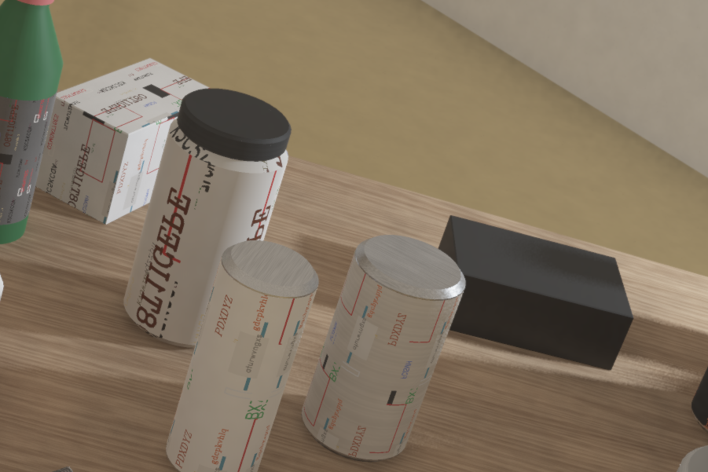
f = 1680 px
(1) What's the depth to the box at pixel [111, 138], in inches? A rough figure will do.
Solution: 44 inches
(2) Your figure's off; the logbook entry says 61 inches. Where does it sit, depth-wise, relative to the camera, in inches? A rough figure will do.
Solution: 61 inches
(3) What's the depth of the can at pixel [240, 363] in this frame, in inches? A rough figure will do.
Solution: 48 inches
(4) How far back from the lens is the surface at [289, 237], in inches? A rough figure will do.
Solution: 66 inches
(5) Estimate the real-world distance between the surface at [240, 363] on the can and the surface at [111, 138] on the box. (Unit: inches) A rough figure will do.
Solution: 16 inches
